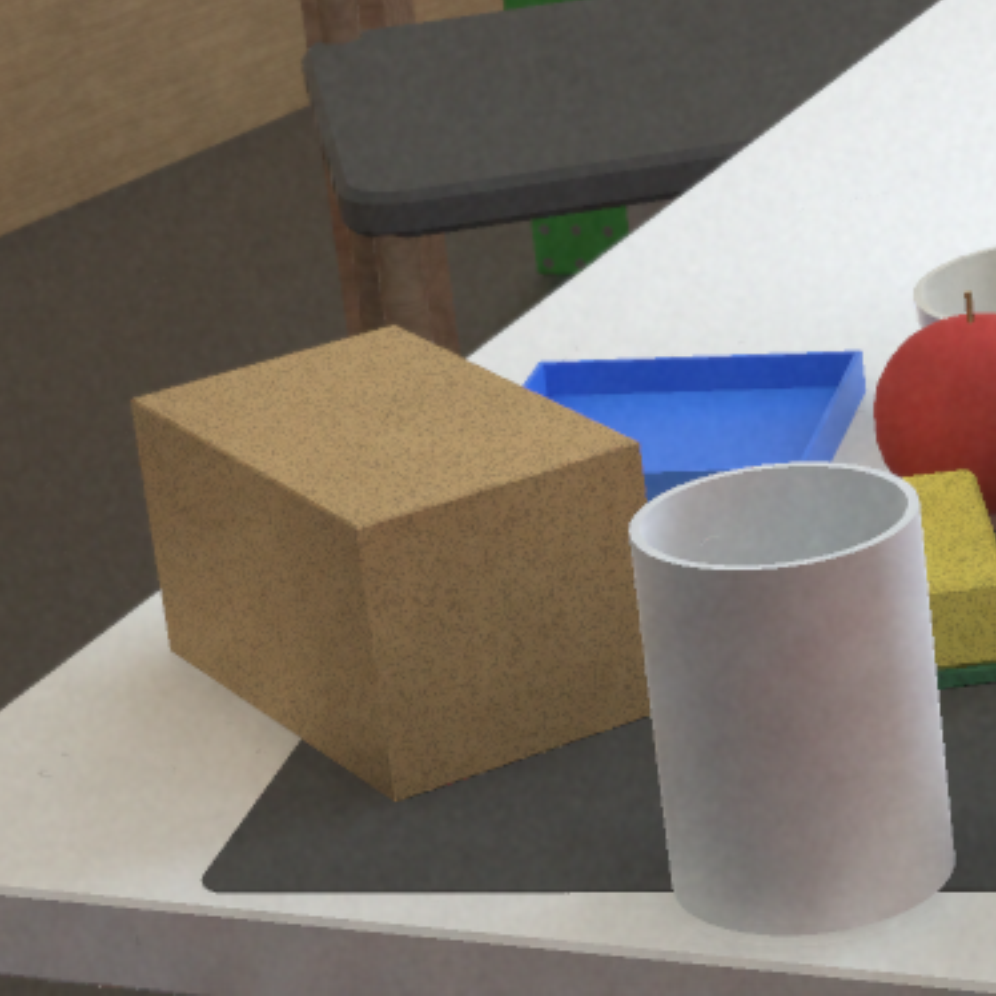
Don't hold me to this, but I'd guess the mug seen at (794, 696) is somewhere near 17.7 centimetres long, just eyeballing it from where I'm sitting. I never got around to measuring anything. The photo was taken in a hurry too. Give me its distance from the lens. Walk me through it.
Actual span ≈ 12.9 cm
Endpoints: (767, 464), (824, 930)
Span in pixels = √((824 - 767)² + (930 - 464)²) = 469 px
Focal length ≈ 4420 px
Distance = focal length × actual span / span in pixels = 4420 × 12.9 / 469 = 121.6 cm
